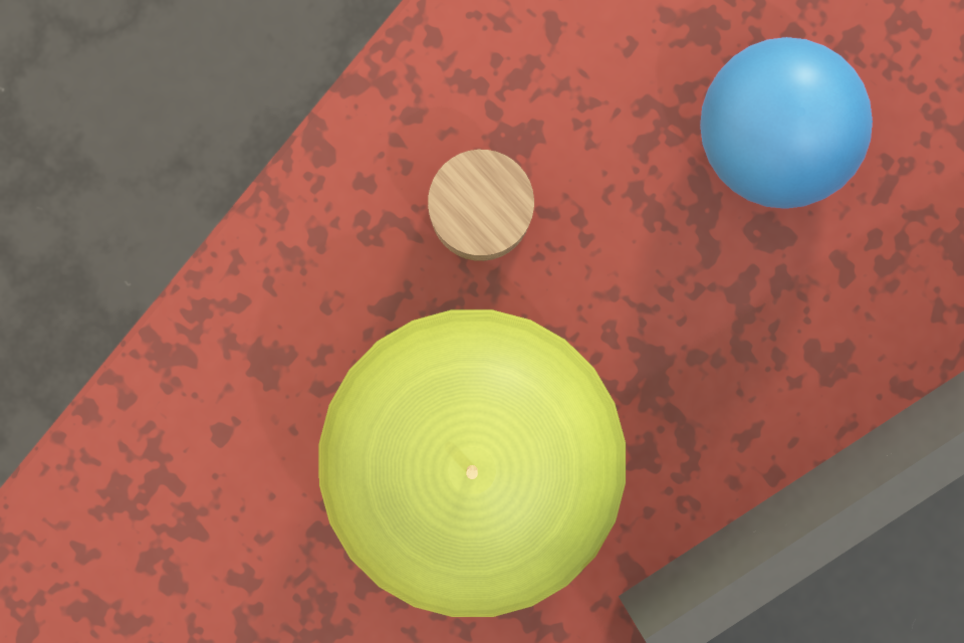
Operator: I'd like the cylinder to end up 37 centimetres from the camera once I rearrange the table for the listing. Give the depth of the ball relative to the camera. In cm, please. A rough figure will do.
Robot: I'd say 44 centimetres.
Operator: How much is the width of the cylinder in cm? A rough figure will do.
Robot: About 3 centimetres across.
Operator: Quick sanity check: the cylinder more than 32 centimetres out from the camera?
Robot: Yep.
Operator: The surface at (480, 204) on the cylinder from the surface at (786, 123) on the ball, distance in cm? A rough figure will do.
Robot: They're about 8 centimetres apart.
